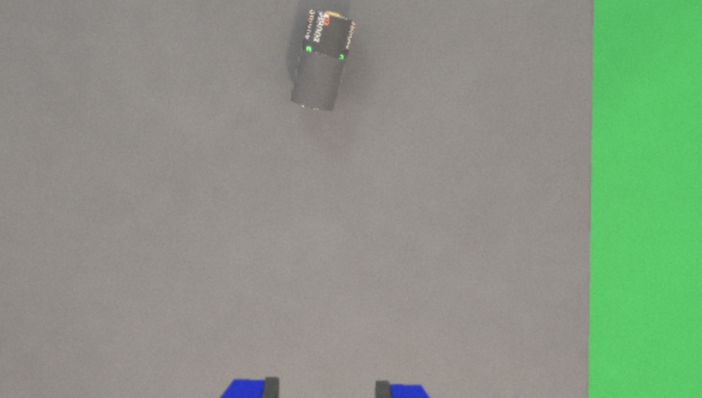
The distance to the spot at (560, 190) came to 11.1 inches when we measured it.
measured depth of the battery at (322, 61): 9.3 inches
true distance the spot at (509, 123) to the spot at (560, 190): 1.7 inches
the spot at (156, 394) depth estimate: 11.7 inches
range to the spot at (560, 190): 11.1 inches
